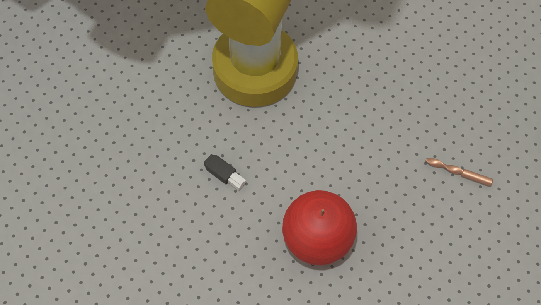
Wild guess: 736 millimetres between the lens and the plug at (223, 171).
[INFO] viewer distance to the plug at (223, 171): 867 millimetres
